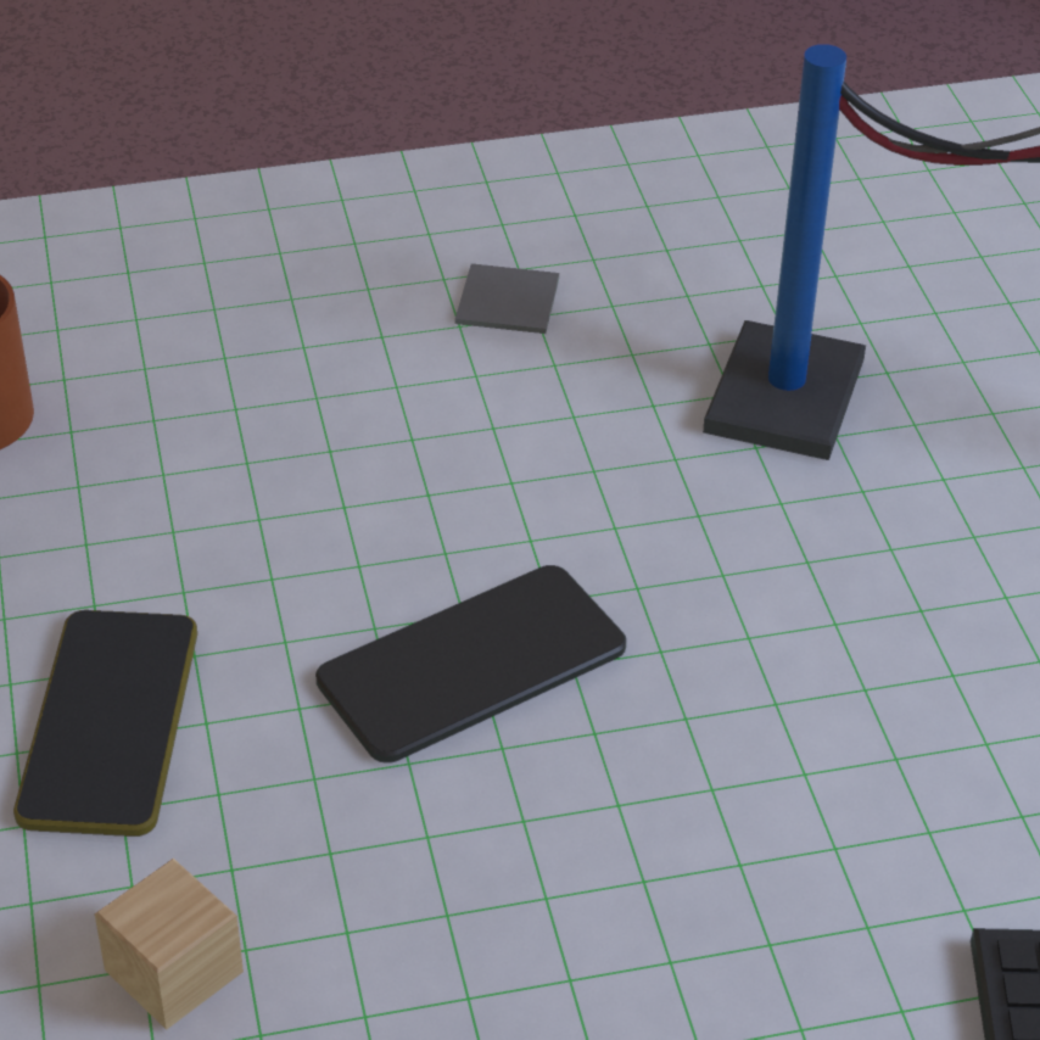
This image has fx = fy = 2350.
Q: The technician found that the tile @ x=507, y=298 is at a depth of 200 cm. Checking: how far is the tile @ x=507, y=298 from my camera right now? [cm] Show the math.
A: Distance from the camera = 200.0 cm (your figure)
There's nothing to calculate: the depth is 200.0 cm.
